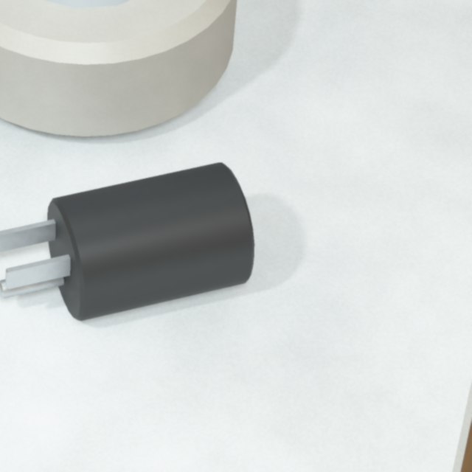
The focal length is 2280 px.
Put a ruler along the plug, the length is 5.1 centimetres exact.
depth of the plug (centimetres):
45.7
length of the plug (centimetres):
5.1
